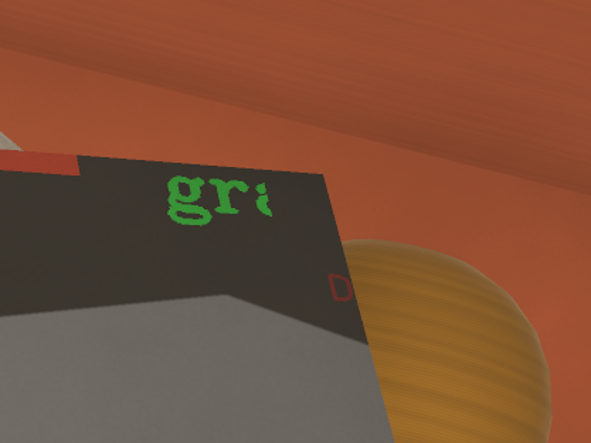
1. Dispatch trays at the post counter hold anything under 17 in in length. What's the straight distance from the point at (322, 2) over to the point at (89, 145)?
4 in
